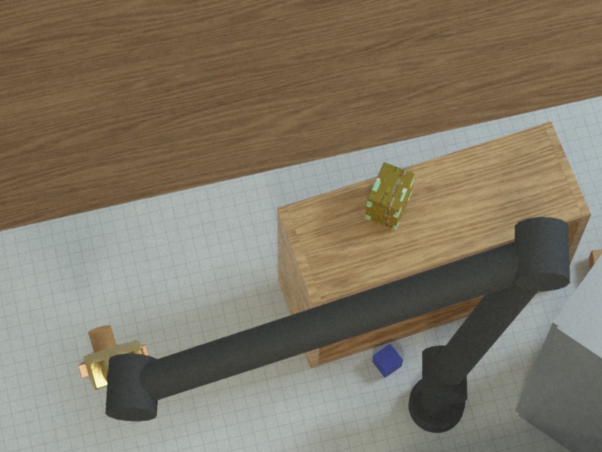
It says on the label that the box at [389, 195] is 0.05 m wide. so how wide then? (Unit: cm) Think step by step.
True size = 5.0 cm (given)
There's nothing to calculate: the width is 5.0 cm.
